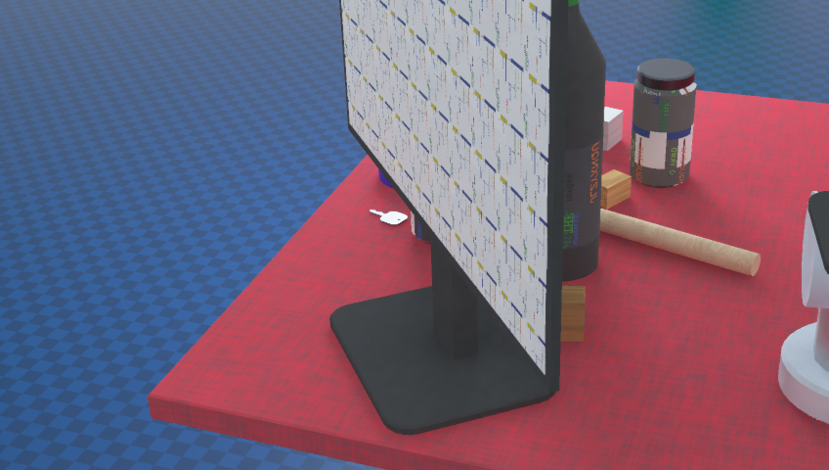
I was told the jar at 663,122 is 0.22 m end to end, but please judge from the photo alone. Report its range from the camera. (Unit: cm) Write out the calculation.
Actual size ≈ 15.2 cm
Endpoints: (659, 187), (666, 59)
Size in the image = √((666 - 659)² + (187 - 59)²) = 128 px
Focal length ≈ 1260 px
Distance from the camera = focal length · actual size / size in the image = 1260 · 15.2 / 128 = 149.6 cm
